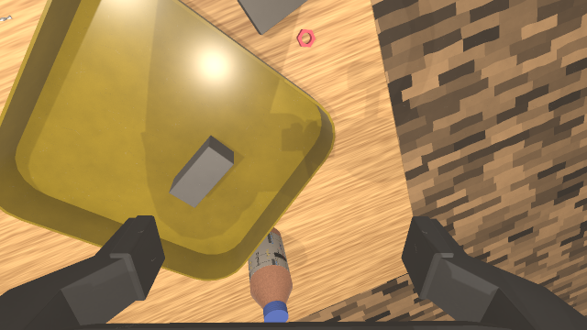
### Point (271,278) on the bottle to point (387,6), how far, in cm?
~102.6cm

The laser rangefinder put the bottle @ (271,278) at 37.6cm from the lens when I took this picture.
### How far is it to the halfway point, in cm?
18.8cm

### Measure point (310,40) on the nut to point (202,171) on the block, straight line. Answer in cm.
~21cm

